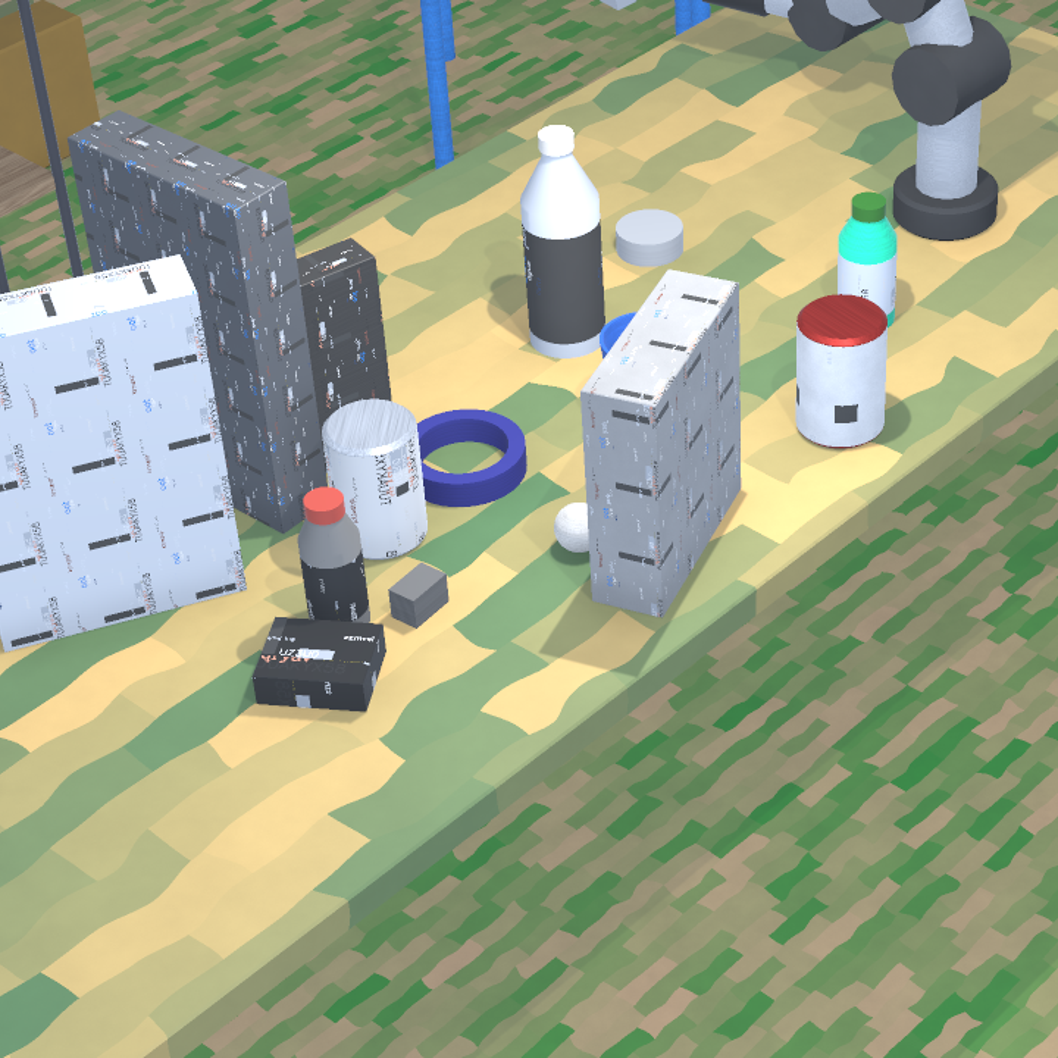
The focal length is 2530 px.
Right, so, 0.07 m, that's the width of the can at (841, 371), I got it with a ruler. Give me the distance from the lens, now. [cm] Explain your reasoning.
Physical span = 7.0 cm (your figure)
Opposite edges: (797, 371), (885, 371)
Span in the image = 885 - 797 = 88 px
Depth = focal length * physical span / span in the image = 2530 * 7.0 / 88 = 201.2 cm
